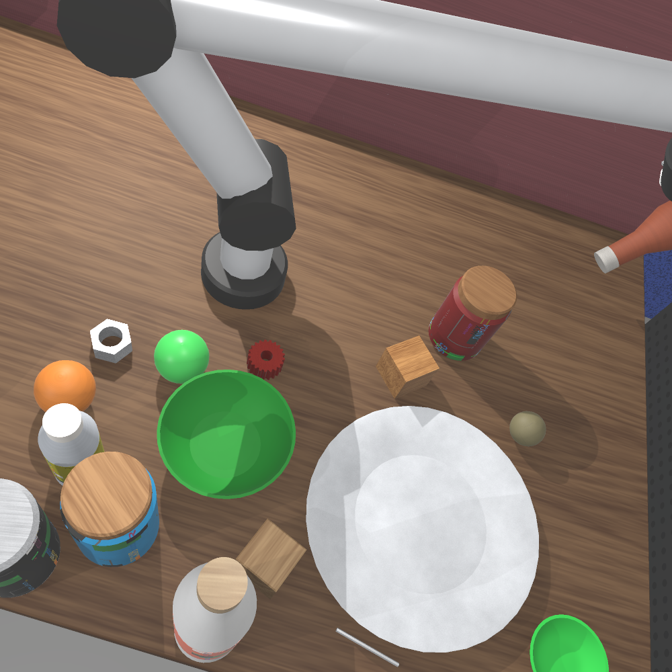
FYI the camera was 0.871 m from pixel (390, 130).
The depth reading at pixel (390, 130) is 0.871 m.
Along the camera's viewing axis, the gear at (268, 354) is 0.687 m out.
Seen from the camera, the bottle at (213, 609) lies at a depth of 0.365 m.
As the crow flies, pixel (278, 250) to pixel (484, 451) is 0.318 m.
